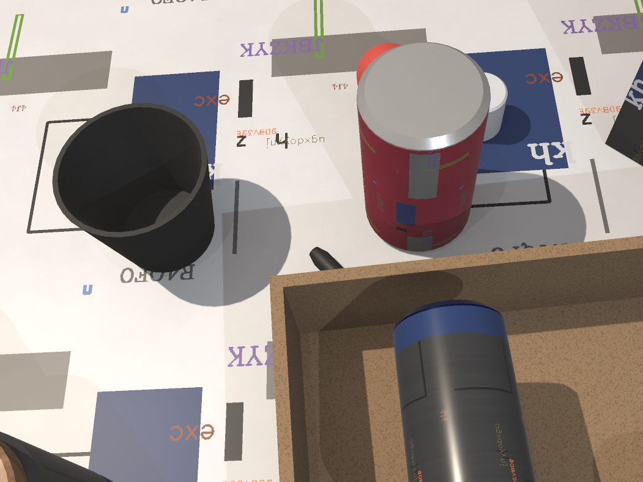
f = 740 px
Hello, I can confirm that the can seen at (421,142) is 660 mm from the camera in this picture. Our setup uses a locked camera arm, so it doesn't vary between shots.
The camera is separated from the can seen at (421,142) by 660 mm.
